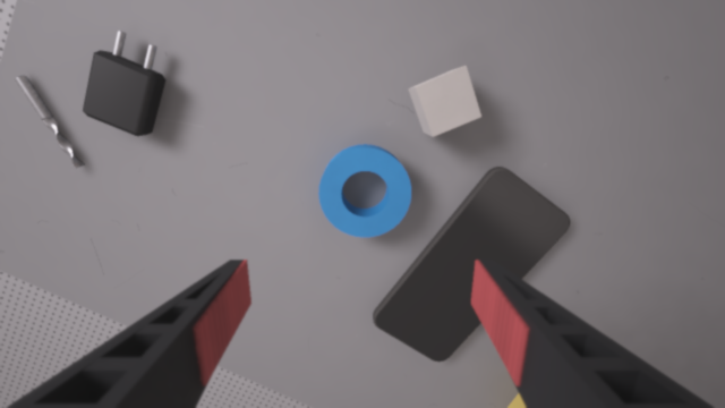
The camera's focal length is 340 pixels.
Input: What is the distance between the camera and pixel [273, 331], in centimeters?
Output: 28.1
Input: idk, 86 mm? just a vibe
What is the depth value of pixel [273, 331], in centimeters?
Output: 28.1
